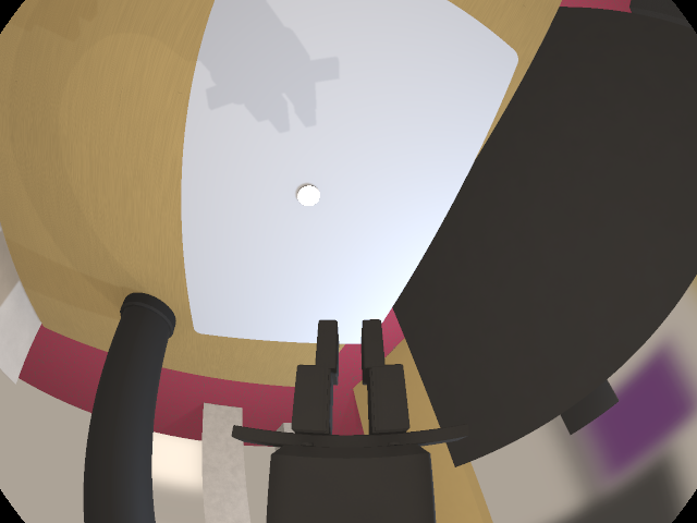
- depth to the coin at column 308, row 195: 24.6cm
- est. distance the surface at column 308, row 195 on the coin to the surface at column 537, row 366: 54.1cm
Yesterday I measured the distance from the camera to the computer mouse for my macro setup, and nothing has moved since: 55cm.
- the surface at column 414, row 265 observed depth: 34.1cm
